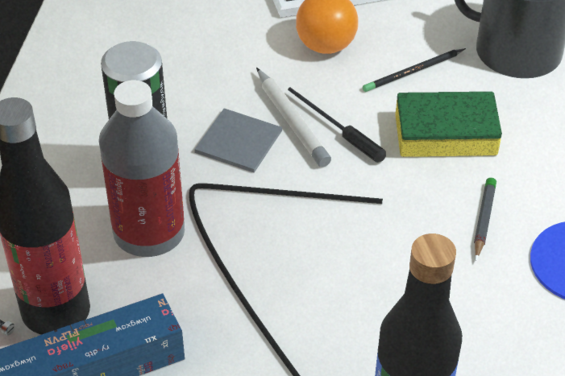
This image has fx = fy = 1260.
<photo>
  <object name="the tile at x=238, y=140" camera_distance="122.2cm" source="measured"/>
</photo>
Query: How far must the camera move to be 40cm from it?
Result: 82.2cm.
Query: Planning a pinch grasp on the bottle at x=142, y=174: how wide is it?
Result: 6.4cm.
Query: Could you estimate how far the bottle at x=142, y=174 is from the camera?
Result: 105.2cm.
